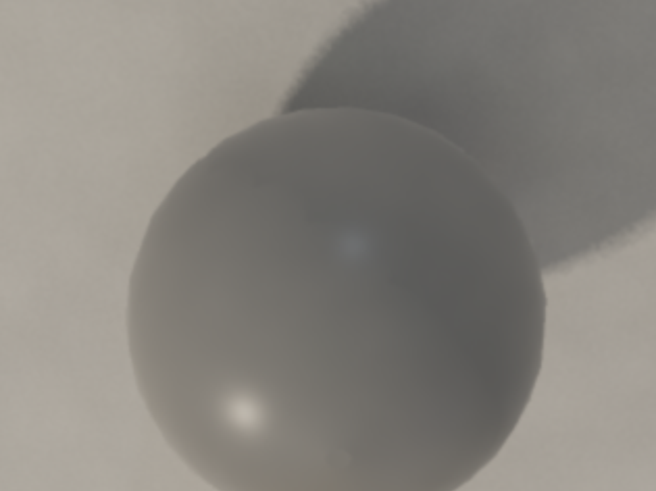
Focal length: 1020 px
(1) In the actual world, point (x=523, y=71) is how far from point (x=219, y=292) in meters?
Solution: 0.063
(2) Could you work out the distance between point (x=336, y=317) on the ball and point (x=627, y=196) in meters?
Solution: 0.071
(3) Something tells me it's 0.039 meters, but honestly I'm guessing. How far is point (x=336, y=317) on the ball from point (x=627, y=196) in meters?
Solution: 0.071
